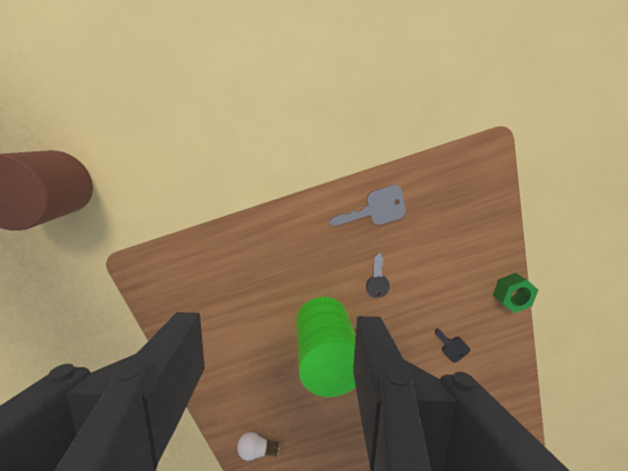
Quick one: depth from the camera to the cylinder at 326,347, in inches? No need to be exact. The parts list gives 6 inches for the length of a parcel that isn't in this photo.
~8 inches
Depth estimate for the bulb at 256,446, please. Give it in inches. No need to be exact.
~11 inches
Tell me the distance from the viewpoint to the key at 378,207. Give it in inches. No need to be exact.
~9 inches
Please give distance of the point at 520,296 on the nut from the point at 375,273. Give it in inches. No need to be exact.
~5 inches
